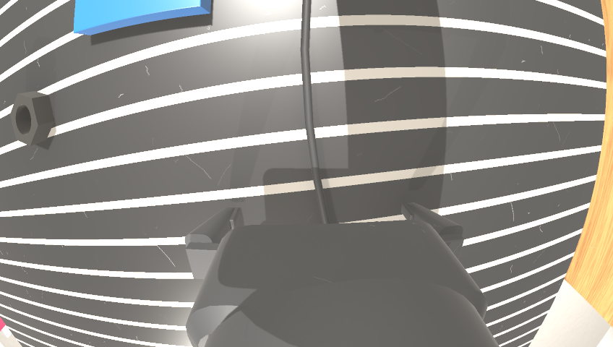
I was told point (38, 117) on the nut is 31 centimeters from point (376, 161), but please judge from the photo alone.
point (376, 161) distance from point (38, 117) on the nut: 21.2 centimeters
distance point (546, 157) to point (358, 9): 16.9 centimeters
